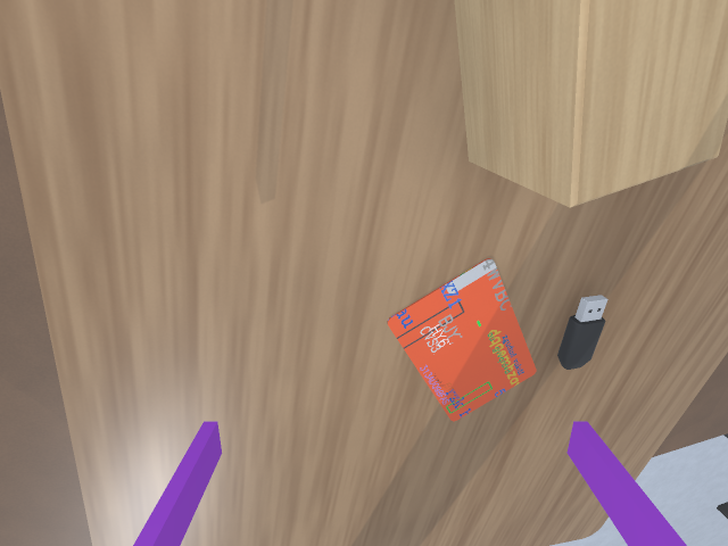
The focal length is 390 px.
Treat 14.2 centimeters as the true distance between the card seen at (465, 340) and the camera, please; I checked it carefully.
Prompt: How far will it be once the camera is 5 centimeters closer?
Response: That comes to 9.2 centimeters.

